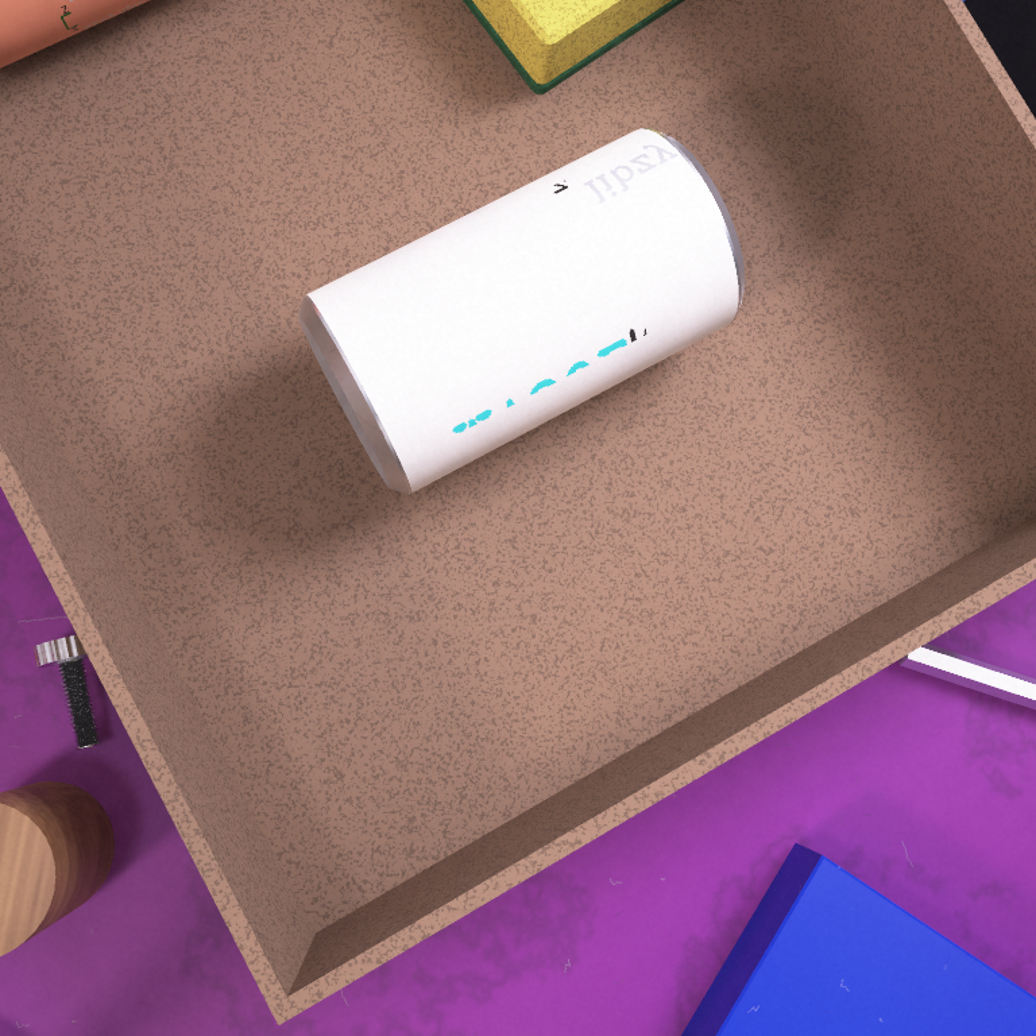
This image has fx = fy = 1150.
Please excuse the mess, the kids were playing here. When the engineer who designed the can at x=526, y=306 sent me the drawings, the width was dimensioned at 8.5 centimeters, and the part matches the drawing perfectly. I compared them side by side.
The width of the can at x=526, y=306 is 8.5 centimeters.
